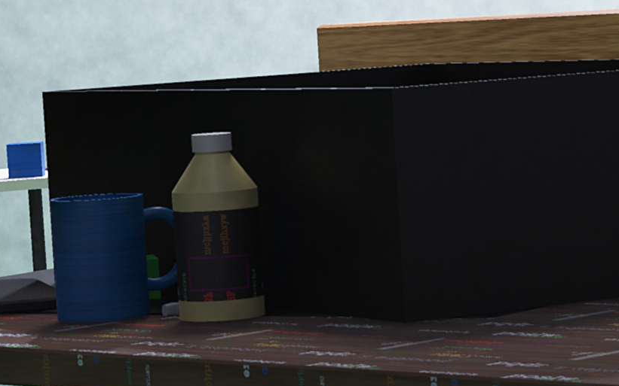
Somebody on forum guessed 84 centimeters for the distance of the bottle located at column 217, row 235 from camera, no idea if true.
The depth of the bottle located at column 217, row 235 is 241 centimeters.
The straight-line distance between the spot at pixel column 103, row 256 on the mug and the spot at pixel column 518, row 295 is 33 centimeters.
